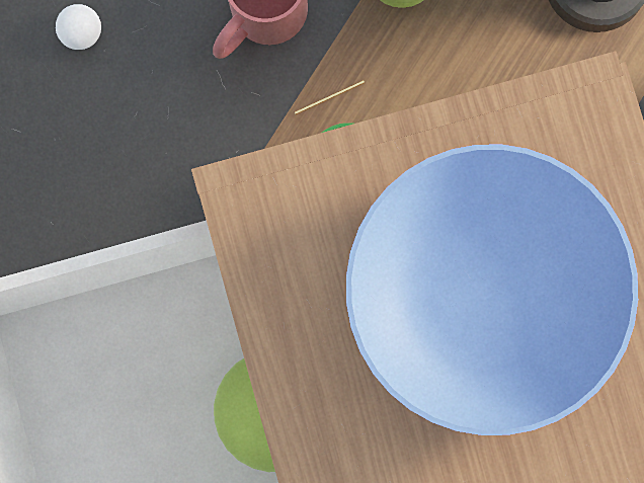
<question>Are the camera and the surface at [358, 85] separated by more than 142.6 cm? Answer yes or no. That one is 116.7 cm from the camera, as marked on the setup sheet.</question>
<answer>no</answer>
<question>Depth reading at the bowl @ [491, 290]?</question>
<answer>approx. 75.2 cm</answer>
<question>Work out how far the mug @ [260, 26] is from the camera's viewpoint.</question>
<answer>approx. 112.3 cm</answer>
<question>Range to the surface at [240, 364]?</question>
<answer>approx. 83.9 cm</answer>
